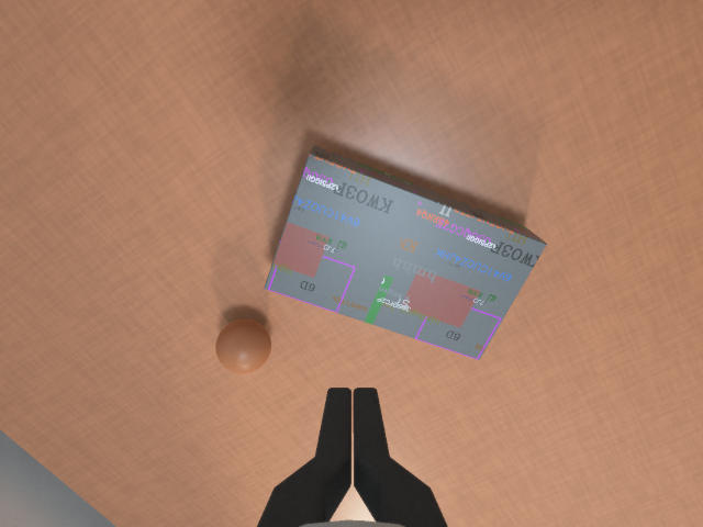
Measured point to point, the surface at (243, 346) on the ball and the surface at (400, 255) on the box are 16 centimeters apart.
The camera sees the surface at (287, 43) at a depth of 33 centimeters.
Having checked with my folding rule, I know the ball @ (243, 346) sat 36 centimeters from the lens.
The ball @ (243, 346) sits 36 centimeters from the camera.
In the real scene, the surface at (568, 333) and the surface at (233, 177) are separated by 34 centimeters, point to point.
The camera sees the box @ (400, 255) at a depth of 33 centimeters.
